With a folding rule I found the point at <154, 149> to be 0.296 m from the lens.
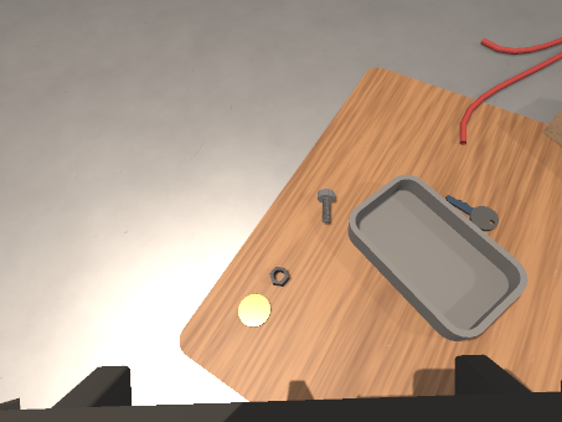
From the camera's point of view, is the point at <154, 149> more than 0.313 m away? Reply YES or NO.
NO.

